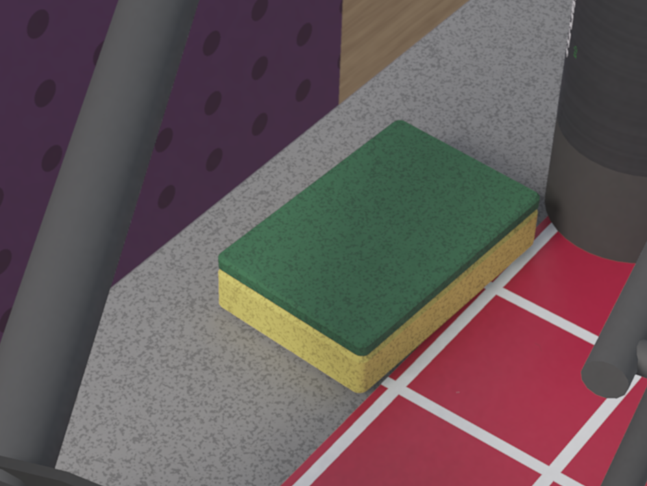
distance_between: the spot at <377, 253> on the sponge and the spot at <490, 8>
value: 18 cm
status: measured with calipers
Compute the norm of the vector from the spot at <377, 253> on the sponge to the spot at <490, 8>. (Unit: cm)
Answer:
18cm
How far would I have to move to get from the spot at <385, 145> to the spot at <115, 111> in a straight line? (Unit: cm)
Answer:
17.7cm
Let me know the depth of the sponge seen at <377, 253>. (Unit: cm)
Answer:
58.2cm
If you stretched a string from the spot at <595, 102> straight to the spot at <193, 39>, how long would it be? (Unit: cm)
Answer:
53.3cm
